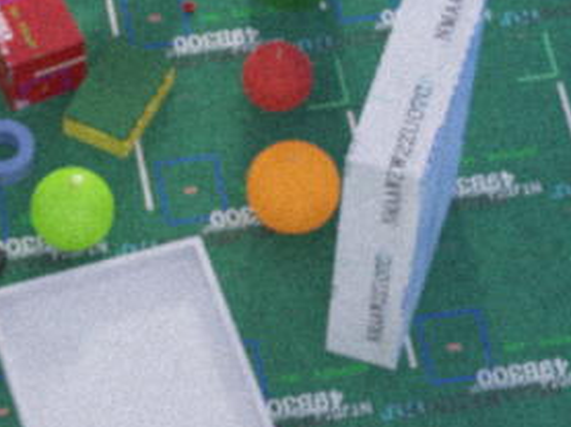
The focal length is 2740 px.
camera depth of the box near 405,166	2 m.
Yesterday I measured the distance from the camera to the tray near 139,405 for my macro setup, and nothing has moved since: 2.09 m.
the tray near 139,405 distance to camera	2.09 m.
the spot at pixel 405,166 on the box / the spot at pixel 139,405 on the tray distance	0.32 m.
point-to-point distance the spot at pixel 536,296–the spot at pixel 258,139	0.26 m.
